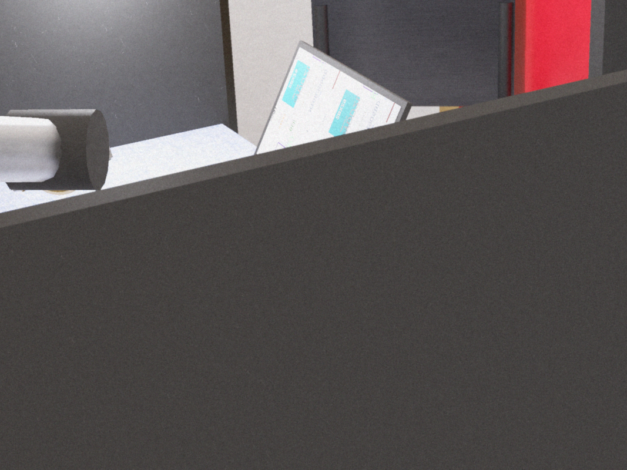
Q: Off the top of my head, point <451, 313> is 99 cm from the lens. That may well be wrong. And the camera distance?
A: 85.3 cm
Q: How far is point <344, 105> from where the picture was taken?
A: 176.3 cm
